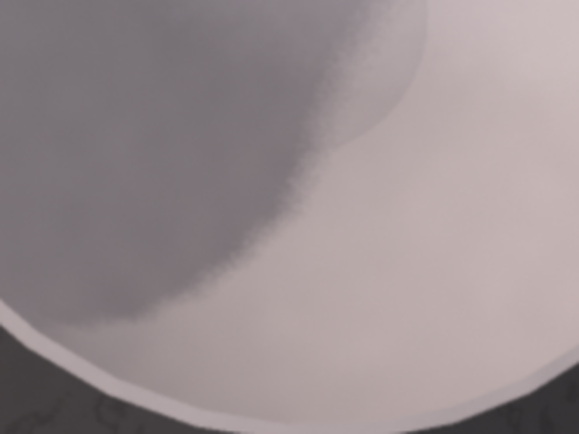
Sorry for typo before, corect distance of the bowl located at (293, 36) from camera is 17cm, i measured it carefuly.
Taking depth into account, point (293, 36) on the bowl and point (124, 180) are 4.7cm apart.
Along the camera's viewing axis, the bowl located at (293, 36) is 17cm out.
